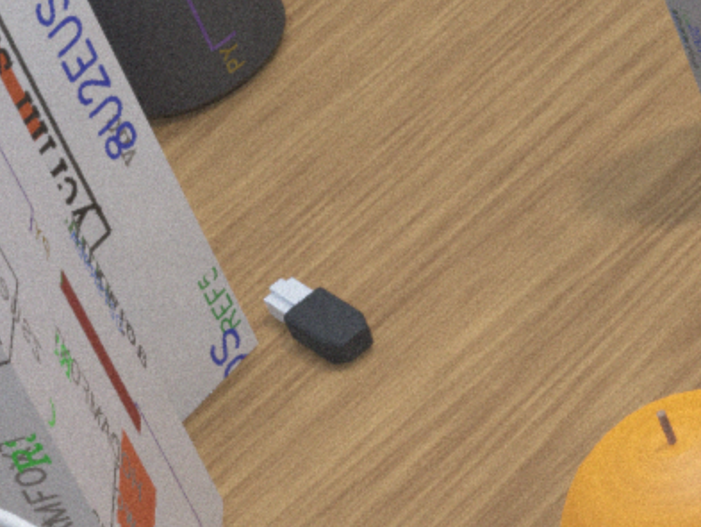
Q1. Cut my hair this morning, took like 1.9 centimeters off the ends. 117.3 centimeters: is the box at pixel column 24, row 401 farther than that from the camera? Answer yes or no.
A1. no

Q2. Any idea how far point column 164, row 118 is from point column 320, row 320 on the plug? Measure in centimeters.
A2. about 16 centimeters

